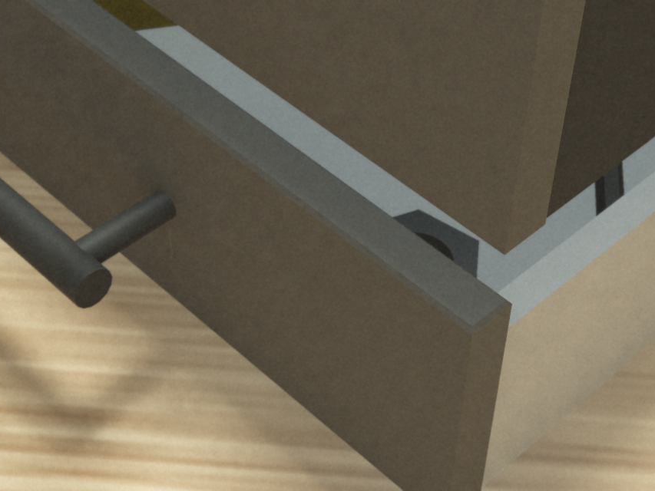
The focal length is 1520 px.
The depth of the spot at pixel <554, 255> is 32.9 centimeters.
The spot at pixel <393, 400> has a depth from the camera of 33.4 centimeters.
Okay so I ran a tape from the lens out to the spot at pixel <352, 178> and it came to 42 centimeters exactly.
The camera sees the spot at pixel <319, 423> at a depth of 38.1 centimeters.
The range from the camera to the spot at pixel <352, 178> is 42 centimeters.
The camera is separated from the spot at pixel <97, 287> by 34.6 centimeters.
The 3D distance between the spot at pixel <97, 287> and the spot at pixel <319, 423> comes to 7.1 centimeters.
